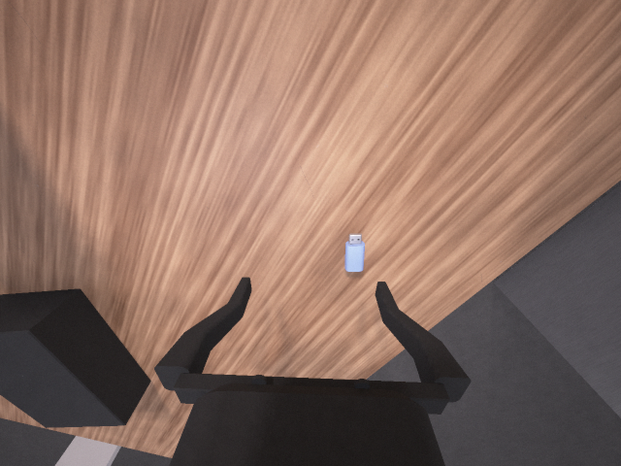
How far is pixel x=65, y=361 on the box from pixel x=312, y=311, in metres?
0.184 m.

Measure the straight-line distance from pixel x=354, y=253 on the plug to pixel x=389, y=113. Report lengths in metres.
0.084 m.

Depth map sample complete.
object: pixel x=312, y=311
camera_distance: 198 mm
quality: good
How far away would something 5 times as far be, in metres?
0.99 m.

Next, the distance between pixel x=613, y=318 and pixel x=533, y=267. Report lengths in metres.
0.294 m.

